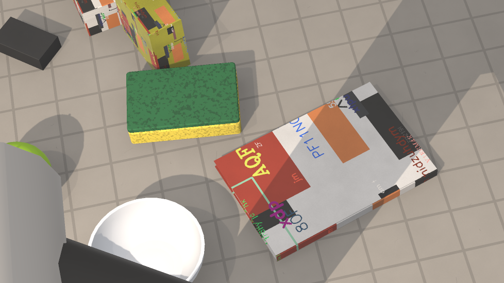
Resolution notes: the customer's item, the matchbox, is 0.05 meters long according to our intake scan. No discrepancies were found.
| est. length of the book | 0.18 meters |
